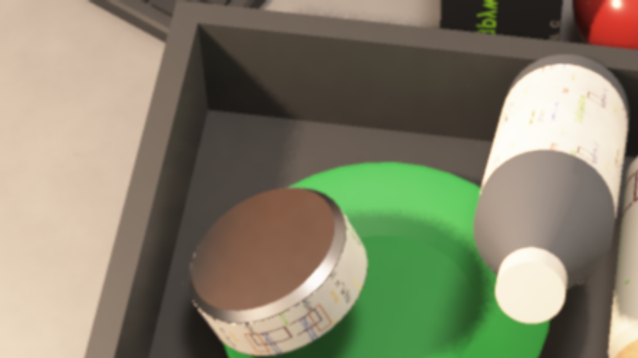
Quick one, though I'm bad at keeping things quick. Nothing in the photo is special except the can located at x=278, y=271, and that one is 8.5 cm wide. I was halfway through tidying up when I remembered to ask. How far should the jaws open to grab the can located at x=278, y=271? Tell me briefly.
The width across the can located at x=278, y=271 works out to 8.5 cm.
